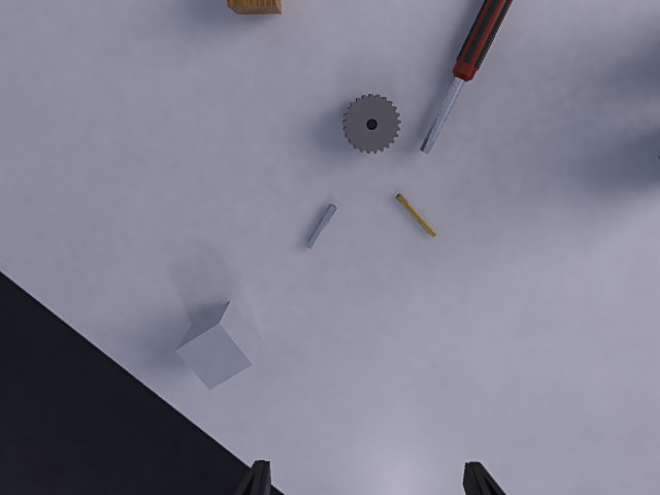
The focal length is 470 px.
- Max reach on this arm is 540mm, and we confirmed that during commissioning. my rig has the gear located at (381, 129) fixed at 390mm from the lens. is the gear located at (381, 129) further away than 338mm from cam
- Yes
